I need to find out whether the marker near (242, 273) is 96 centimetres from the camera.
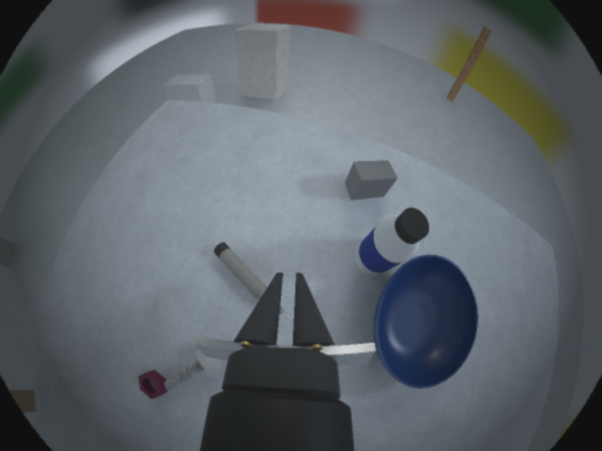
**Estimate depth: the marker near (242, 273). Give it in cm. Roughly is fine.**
21

